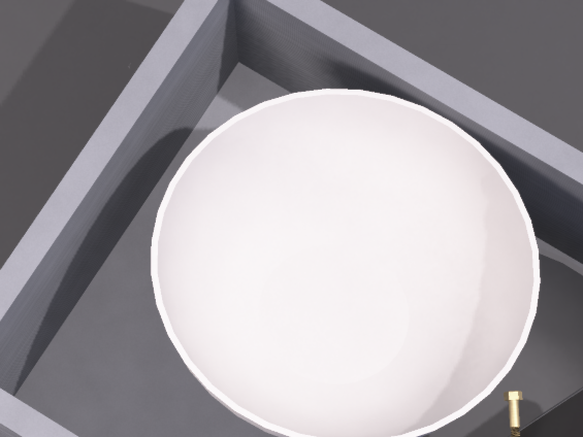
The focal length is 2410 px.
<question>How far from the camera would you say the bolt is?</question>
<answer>46.1 in</answer>
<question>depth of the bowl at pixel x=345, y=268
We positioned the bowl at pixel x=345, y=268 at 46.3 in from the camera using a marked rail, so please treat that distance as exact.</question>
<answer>46.3 in</answer>
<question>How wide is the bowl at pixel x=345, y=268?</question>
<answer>7 in</answer>
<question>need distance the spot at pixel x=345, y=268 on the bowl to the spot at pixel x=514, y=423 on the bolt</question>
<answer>4.6 in</answer>
